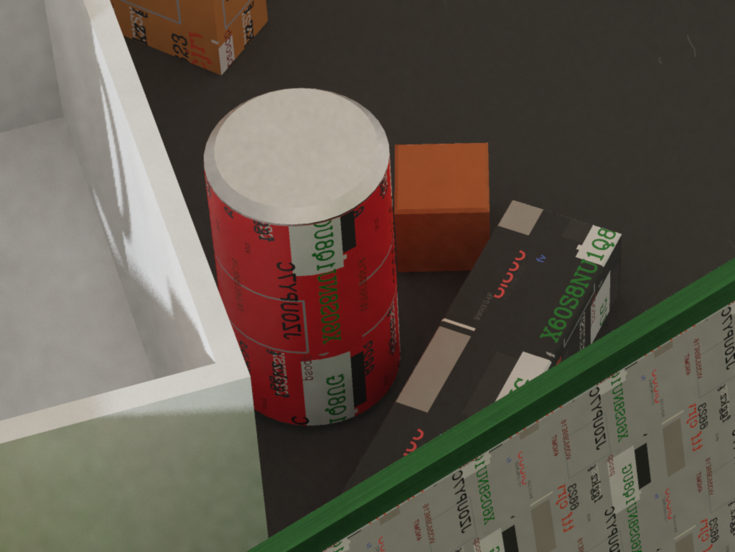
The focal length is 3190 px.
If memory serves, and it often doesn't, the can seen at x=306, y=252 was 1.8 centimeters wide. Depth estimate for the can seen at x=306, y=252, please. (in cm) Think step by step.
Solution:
Actual size ~ 6.5 cm
Edges: (215, 263), (394, 251)
Size in pixels = sqrt((394 - 215)**2 + (263 - 251)**2) = 179 px
Depth = focal length * actual size / size in pixels = 3190 * 6.5 / 179 = 115.8 cm
